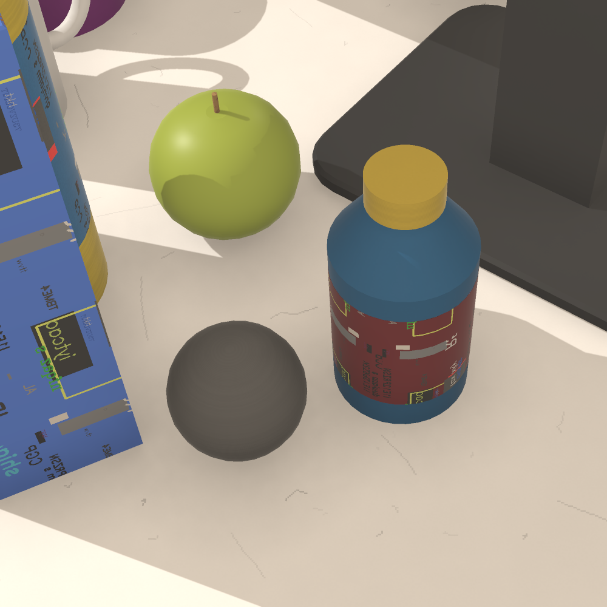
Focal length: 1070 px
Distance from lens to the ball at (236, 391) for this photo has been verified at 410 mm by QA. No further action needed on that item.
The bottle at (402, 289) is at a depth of 392 mm.
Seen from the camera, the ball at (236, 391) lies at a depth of 410 mm.
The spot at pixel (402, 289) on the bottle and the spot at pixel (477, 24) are 274 mm apart.
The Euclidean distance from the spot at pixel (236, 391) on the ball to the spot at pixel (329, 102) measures 234 mm.
